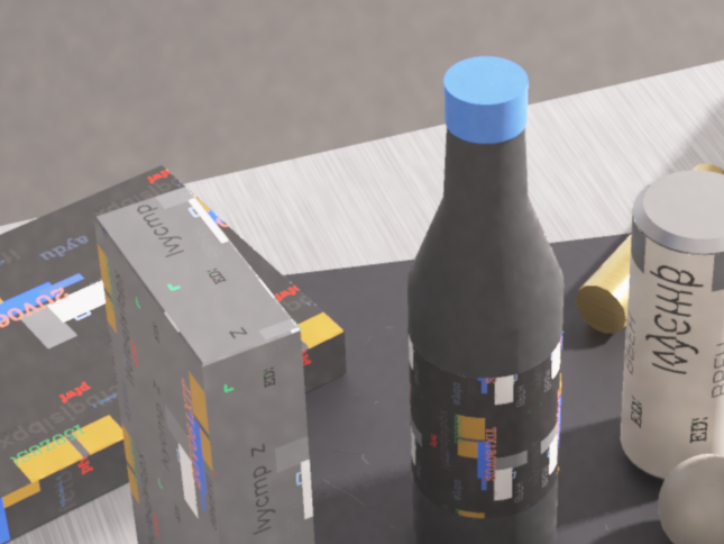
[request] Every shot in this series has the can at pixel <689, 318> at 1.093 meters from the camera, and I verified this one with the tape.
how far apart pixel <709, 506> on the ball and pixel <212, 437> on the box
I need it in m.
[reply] 0.28 meters
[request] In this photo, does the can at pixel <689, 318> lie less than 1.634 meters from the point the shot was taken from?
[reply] yep
